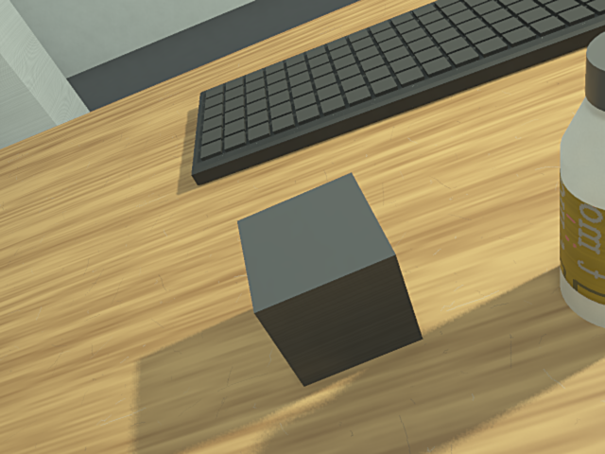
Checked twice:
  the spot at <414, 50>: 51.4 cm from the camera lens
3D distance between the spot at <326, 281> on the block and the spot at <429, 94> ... 28.3 cm
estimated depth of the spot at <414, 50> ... 51.4 cm
